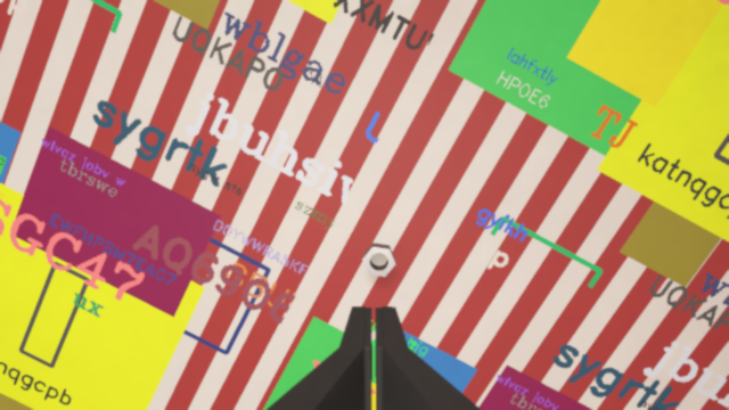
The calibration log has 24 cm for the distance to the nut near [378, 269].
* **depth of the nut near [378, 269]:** 24 cm
